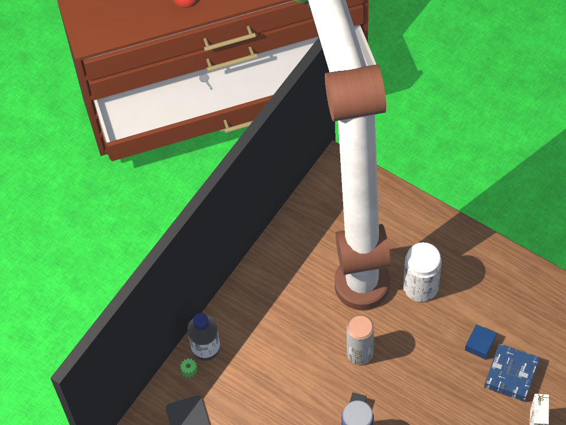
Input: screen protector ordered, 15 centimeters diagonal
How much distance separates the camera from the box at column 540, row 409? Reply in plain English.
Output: 311 centimeters, roughly.
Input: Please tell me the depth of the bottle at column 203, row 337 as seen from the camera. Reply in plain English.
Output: It's 320 centimeters away.
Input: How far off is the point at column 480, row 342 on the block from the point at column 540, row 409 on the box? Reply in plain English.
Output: approx 21 centimeters
